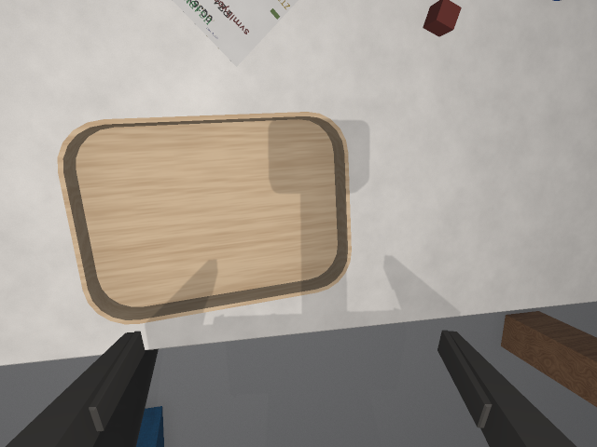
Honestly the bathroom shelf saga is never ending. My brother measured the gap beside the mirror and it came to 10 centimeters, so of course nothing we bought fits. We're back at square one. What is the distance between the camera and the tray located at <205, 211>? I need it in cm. 39.1
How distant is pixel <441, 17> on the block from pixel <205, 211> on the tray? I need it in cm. 35.6
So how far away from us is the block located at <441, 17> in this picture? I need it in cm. 39.9
